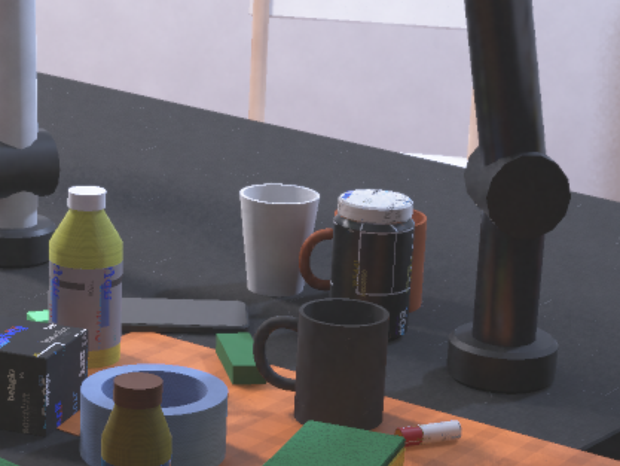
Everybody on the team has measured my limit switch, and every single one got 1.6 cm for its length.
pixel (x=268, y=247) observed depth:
171.5 cm
